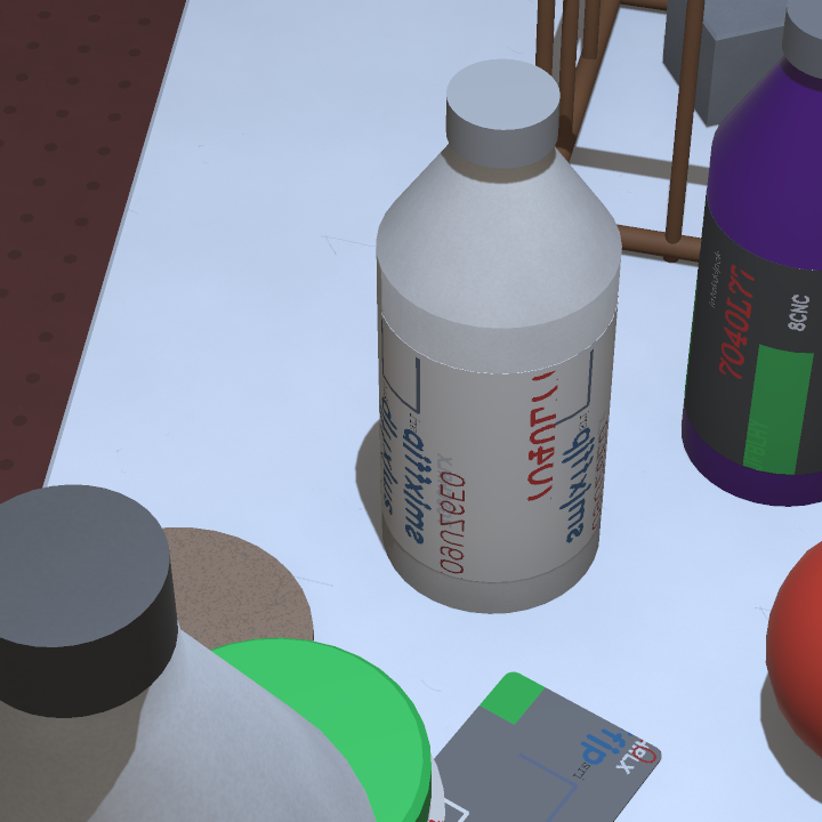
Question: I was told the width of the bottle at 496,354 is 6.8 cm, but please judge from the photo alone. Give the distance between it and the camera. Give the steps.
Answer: True size ≈ 6.6 cm
Edges: (378, 336), (614, 336)
Size in the image = 614 - 378 = 236 px
Focal length ≈ 2400 px
Depth = focal length × true size / size in the image = 2400 × 6.6 / 236 = 67.1 cm
